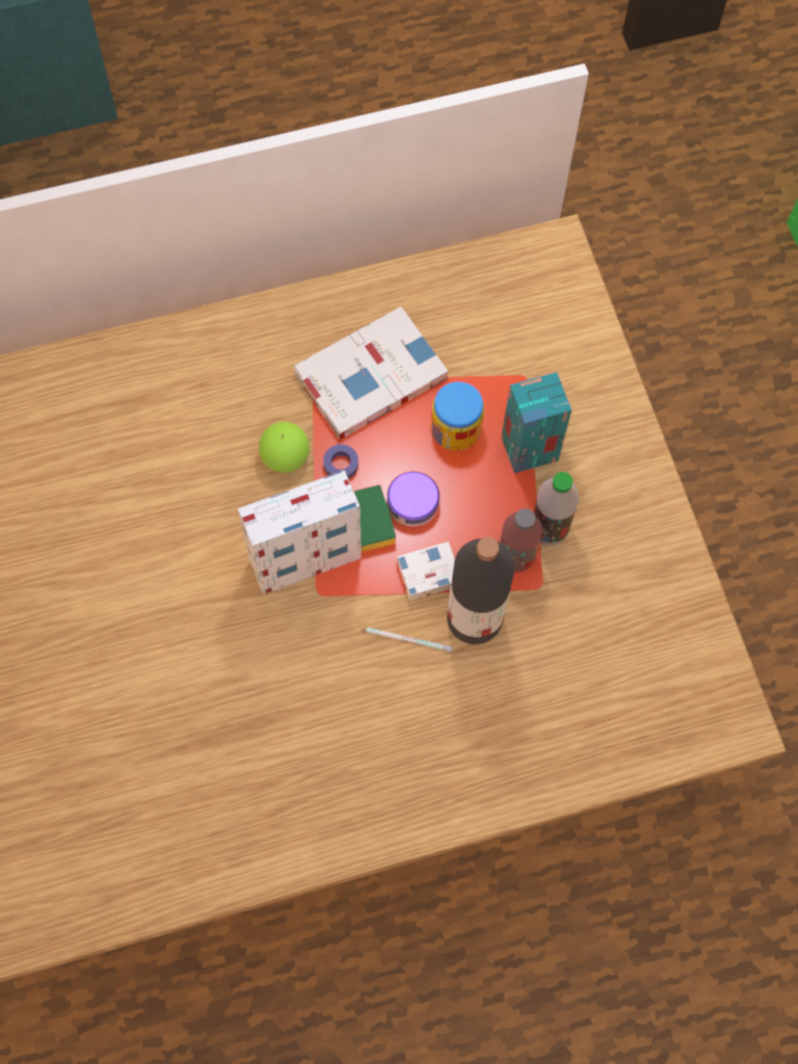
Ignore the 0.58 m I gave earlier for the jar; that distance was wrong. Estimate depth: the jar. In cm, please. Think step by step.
Real size ≈ 8.4 cm
Endpoints: (431, 416), (483, 416)
Size in the image = 483 − 431 = 52 px
Focal length ≈ 1530 px
Distance = focal length × real size / size in the image = 1530 × 8.4 / 52 = 247.2 cm
